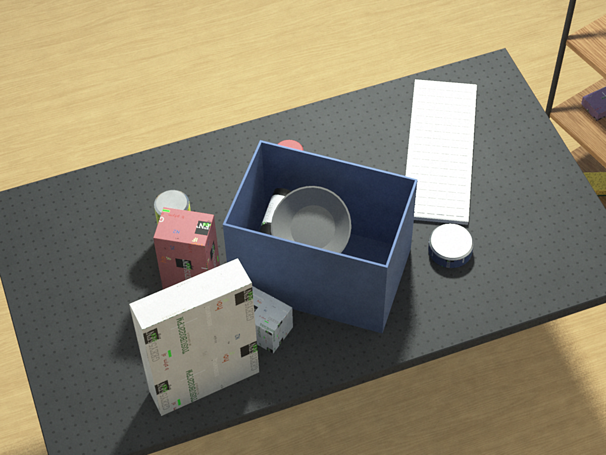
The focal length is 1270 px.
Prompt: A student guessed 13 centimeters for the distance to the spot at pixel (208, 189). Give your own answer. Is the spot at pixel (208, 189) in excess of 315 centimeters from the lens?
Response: nope

